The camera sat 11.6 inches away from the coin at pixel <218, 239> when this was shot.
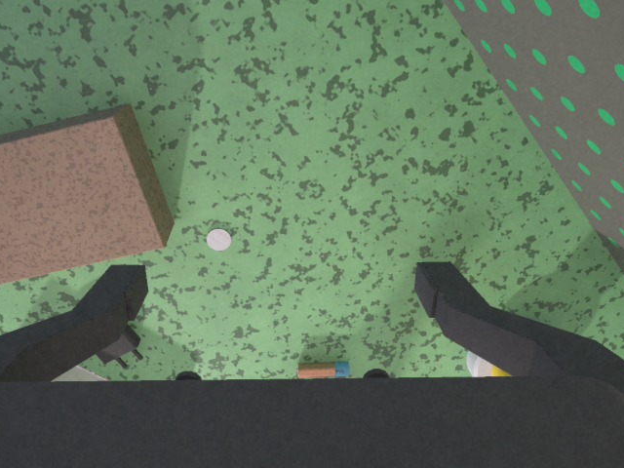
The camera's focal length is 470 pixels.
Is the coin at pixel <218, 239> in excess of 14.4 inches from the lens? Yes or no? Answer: no
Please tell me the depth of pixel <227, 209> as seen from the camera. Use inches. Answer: about 11.3 inches
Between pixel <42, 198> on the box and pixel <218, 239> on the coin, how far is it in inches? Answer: about 4 inches
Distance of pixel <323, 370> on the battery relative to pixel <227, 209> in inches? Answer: about 5.4 inches
